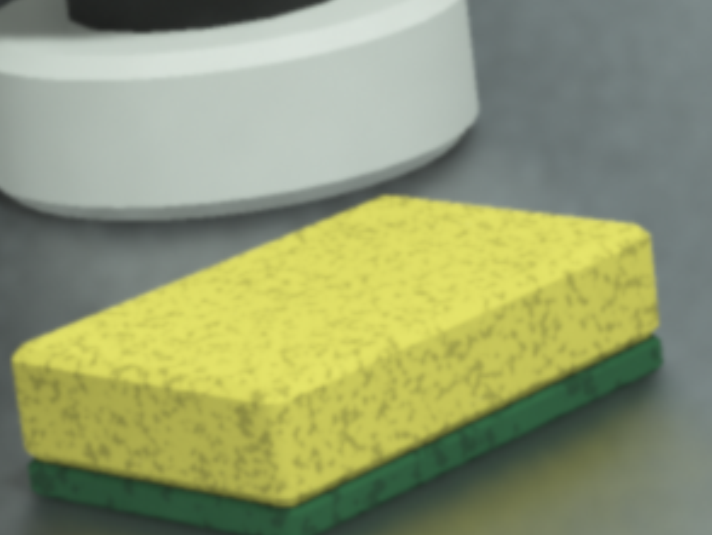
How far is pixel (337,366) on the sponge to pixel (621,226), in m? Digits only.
0.077
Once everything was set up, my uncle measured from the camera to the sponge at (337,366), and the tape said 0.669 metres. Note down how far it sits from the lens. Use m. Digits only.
0.669
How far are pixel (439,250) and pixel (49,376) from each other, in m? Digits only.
0.075
